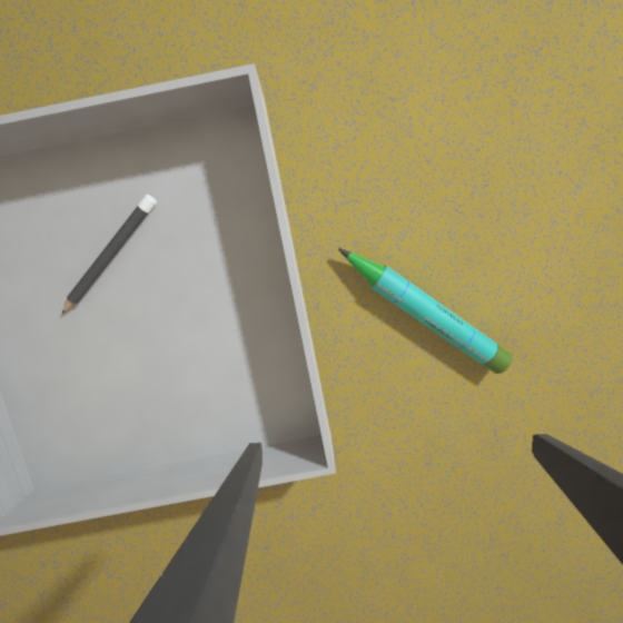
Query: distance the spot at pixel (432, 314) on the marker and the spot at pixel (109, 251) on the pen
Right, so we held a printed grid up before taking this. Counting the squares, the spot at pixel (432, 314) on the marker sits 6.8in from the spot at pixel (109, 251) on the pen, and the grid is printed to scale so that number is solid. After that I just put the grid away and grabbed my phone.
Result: 6.8in
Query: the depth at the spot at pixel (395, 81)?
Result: 7.9in
